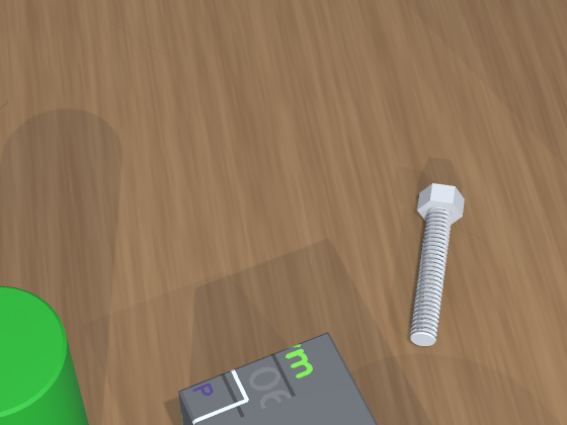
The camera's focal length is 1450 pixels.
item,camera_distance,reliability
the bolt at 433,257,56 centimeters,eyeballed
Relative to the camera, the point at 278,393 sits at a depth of 38.8 centimeters.
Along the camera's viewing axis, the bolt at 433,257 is 44.3 centimeters out.
